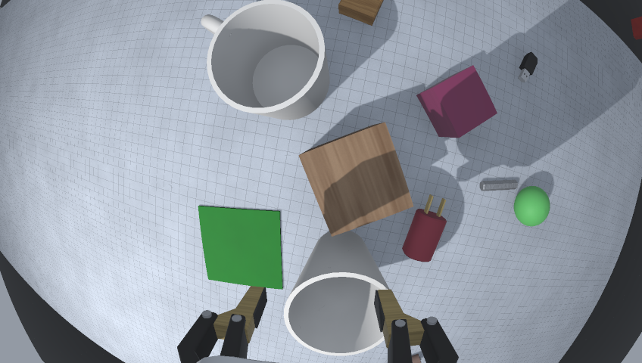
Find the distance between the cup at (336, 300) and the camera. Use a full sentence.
The camera is separated from the cup at (336, 300) by 0.203m.

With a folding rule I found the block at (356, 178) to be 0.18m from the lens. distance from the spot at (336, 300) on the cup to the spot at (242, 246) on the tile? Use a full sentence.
In the real scene, the spot at (336, 300) on the cup and the spot at (242, 246) on the tile are separated by 0.114m, point to point.

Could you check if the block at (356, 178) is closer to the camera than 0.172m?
No

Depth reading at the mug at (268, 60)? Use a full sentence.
The camera sees the mug at (268, 60) at a depth of 0.225m.

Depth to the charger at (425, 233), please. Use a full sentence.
The scene depth at the charger at (425, 233) is 0.219m.

